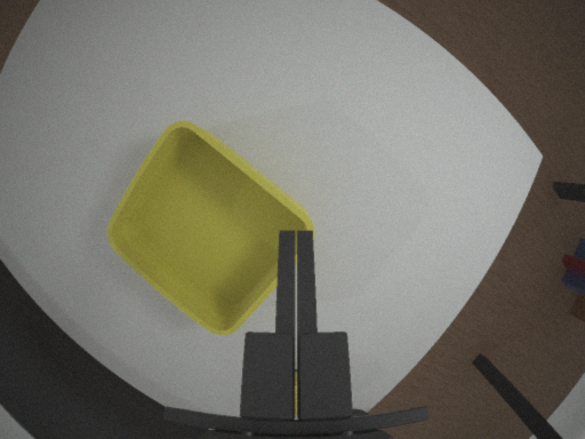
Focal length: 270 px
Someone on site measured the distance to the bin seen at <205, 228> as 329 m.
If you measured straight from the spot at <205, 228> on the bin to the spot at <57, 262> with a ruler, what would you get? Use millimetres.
My estimate is 309 mm.
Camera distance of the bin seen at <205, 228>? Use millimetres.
It looks closer to 329 mm, so I'd double-check that 329 m.
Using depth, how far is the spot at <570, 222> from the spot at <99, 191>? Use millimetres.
2527 mm or so.
